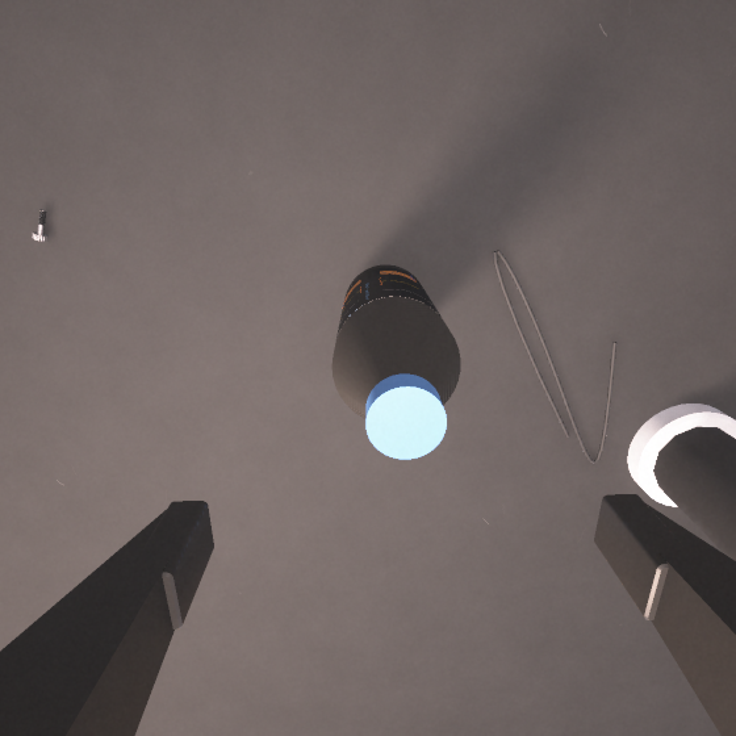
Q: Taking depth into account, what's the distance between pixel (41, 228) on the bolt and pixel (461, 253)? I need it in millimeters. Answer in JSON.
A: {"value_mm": 301}
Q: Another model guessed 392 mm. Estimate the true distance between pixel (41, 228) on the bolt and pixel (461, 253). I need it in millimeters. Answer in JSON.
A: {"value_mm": 301}
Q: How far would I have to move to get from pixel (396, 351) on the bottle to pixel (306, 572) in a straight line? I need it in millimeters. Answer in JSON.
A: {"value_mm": 329}
